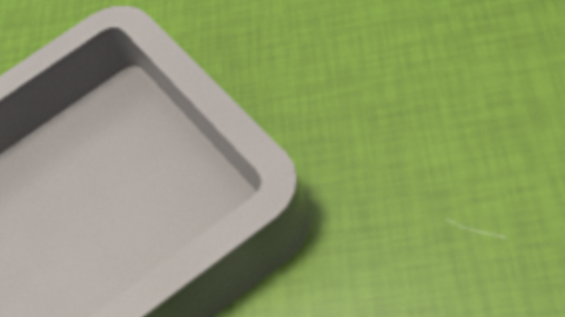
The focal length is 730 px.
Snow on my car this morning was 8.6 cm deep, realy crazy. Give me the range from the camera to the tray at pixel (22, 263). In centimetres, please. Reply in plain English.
The tray at pixel (22, 263) sits 15.3 cm from the camera.
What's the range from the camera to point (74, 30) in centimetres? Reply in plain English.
Relative to the camera, point (74, 30) sits at a depth of 17.1 cm.
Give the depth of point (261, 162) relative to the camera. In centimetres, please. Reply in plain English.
Measured from the camera, point (261, 162) is 14 cm away.
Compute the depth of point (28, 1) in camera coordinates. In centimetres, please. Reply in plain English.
The range from the camera to point (28, 1) is 20.7 cm.
